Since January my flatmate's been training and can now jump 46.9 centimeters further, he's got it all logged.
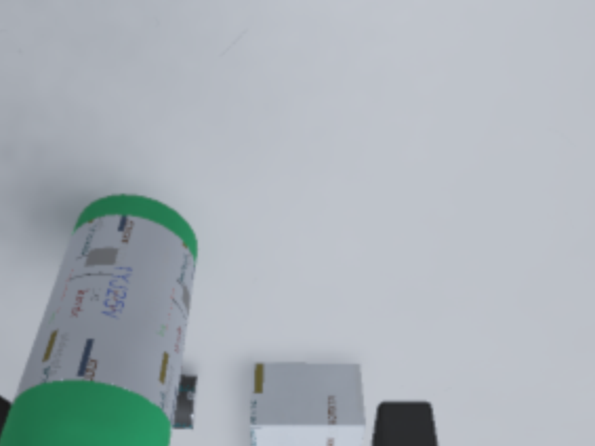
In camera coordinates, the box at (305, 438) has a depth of 33.7 centimeters.
